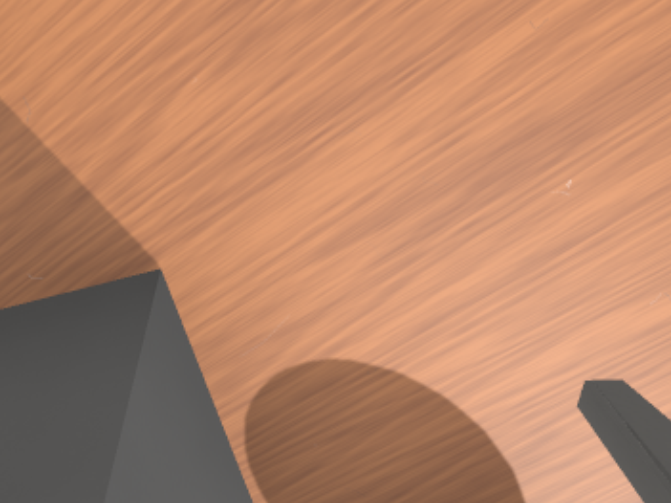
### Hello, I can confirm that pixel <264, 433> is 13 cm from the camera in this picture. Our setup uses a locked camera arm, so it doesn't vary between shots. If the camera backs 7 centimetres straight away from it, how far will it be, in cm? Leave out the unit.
20

